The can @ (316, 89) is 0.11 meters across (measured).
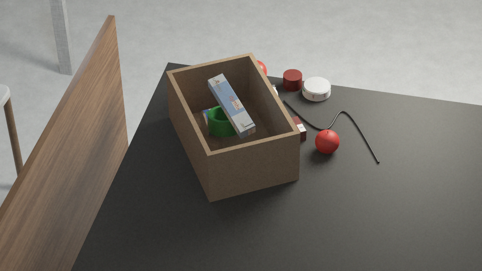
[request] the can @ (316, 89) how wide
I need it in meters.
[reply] 0.11 meters
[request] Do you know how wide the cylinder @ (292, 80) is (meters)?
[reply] about 0.07 meters
